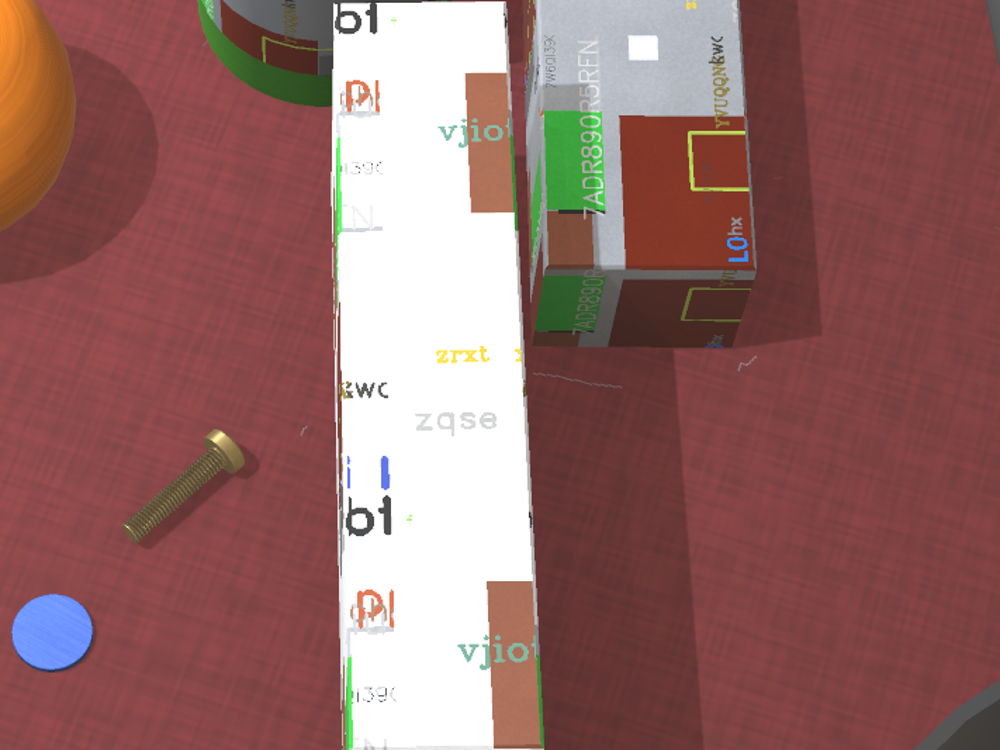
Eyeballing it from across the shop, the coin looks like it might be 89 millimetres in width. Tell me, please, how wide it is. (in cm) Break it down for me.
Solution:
Distance from the camera: about 61.8 cm
Edges: (13, 643), (92, 623)
Size in the image = sqrt((92 - 13)^2 + (643 - 623)^2) = 81 px
Focal length: about 2580 px
Real size = distance from the camera * size in the image / focal length = 61.8 * 81 / 2580 = 1.9 cm
